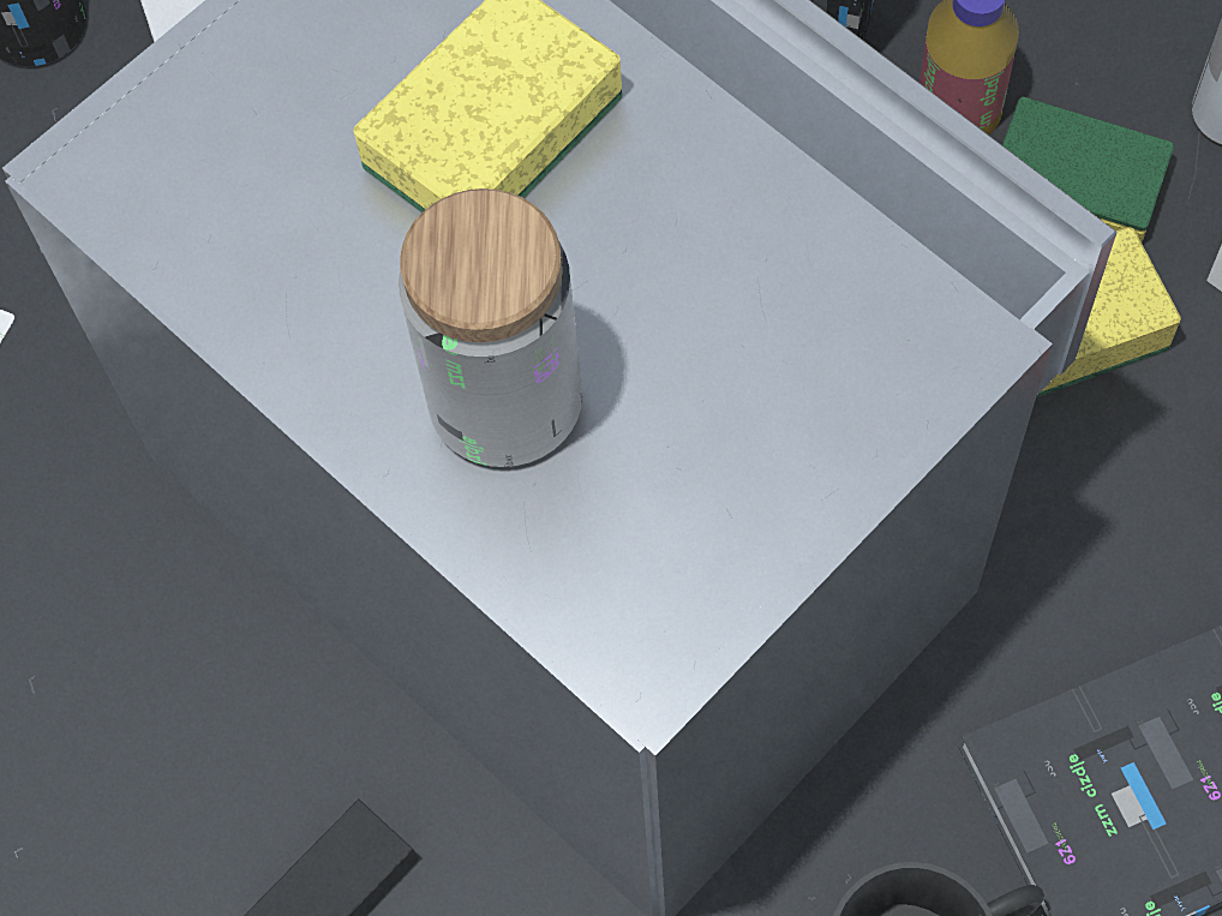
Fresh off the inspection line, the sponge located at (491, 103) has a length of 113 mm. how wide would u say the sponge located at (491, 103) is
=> 77 mm
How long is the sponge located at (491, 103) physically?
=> Based on your figure, 113 mm.
